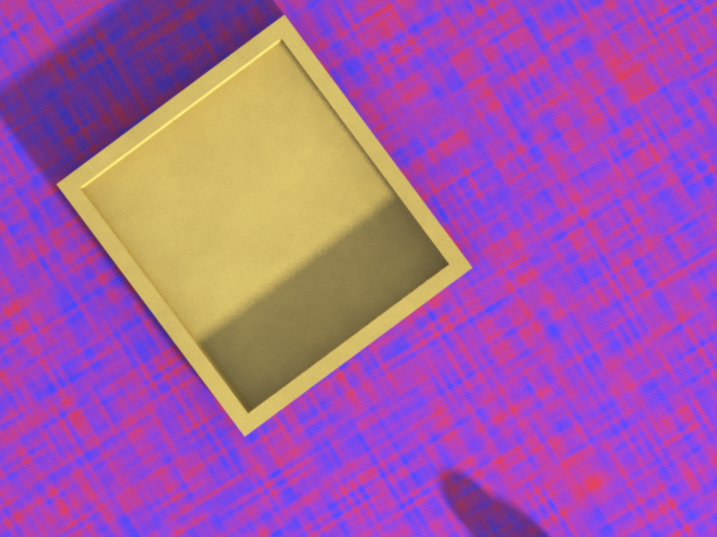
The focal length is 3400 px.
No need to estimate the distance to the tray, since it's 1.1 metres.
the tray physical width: 0.1 metres
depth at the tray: 1.1 metres
